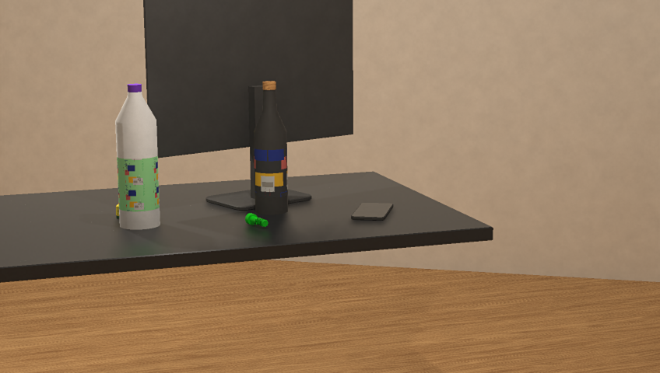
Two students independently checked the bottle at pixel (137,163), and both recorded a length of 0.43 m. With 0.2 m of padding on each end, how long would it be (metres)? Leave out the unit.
0.83

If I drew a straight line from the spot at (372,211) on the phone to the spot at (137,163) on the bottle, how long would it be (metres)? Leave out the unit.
0.75

